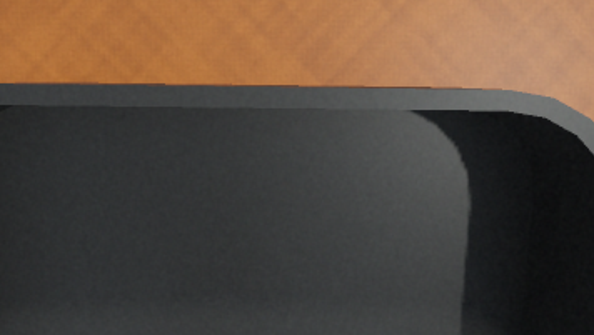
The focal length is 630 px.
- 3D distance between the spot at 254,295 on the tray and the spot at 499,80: 0.09 metres
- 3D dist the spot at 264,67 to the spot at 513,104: 0.07 metres
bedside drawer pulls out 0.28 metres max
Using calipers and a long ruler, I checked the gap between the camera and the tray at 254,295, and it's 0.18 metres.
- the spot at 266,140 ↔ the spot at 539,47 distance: 0.08 metres
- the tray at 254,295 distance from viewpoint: 0.18 metres
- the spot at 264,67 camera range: 0.17 metres
